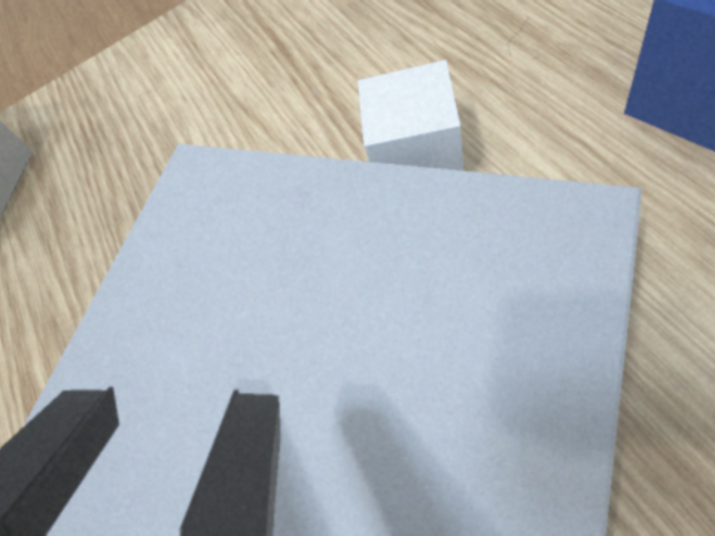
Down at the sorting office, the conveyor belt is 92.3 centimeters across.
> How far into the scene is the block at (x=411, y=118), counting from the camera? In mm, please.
roughly 144 millimetres
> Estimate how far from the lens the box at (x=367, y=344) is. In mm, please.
roughly 118 millimetres
